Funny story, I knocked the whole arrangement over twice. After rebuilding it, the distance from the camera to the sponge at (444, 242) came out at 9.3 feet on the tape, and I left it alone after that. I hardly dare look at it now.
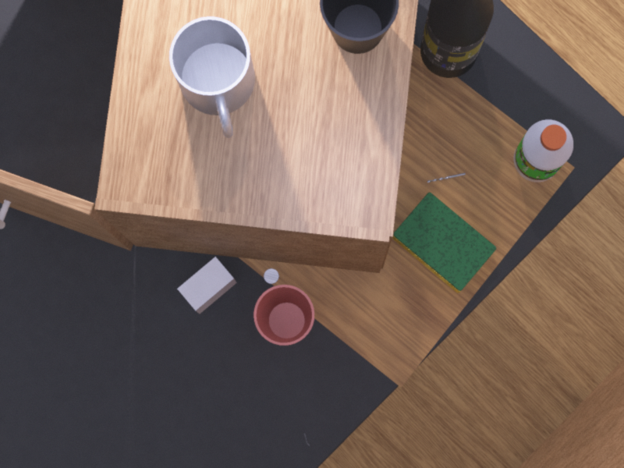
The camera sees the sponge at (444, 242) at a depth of 9.3 feet.
